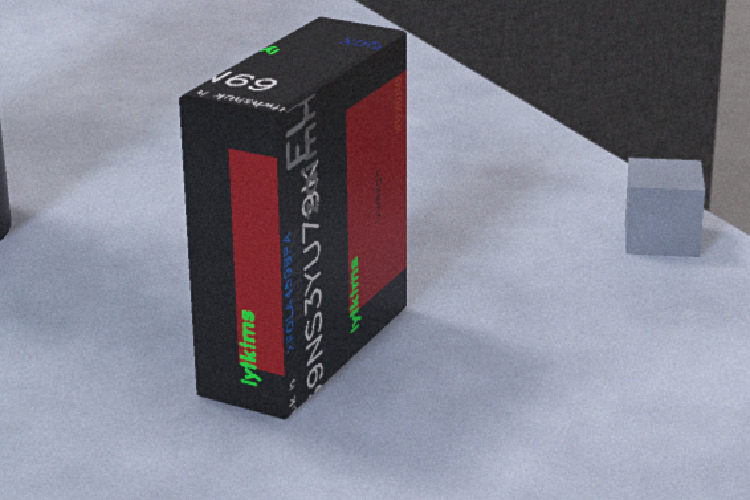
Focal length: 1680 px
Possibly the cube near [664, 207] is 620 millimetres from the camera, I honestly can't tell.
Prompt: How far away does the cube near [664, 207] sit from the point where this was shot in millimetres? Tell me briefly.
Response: The cube near [664, 207] is at a depth of 503 millimetres.

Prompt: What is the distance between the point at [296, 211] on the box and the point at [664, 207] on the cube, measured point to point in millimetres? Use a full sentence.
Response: Taking depth into account, the point at [296, 211] on the box and the point at [664, 207] on the cube are 141 millimetres apart.

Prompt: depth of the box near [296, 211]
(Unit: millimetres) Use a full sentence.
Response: Relative to the camera, the box near [296, 211] sits at a depth of 406 millimetres.

